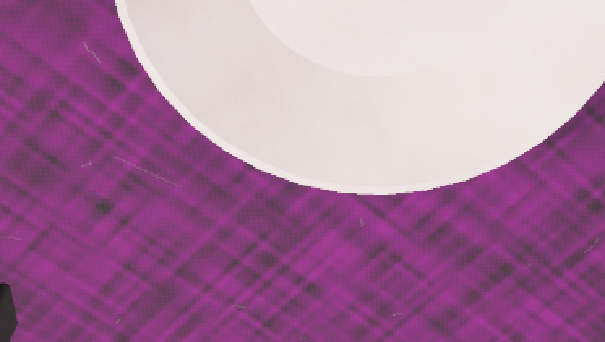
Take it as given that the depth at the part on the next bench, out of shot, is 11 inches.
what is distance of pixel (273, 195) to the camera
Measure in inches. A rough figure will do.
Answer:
15
